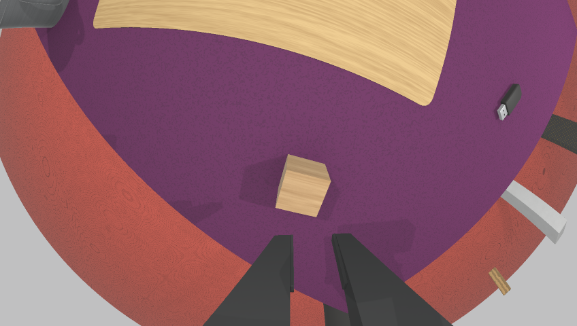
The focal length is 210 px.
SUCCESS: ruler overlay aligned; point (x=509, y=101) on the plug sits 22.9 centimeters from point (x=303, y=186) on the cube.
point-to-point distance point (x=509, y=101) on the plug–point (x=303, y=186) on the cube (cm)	22.9
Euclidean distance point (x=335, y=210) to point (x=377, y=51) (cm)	13.2
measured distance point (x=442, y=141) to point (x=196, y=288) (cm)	192.2
